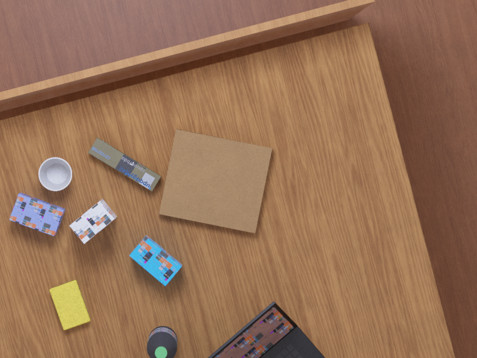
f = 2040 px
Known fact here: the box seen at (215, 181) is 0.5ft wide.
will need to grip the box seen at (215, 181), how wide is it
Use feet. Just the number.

0.5

